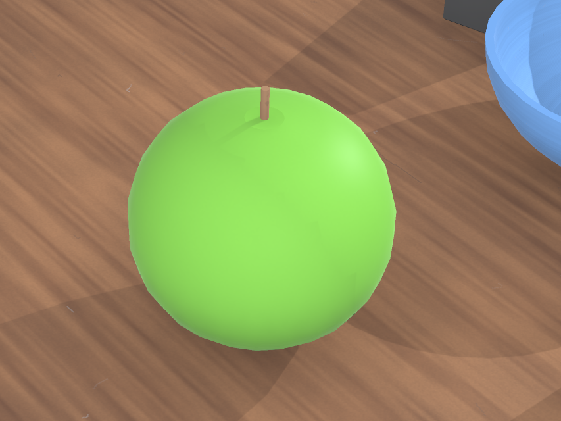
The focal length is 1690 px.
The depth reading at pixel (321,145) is 19 inches.
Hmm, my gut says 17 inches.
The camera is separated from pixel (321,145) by 19 inches.
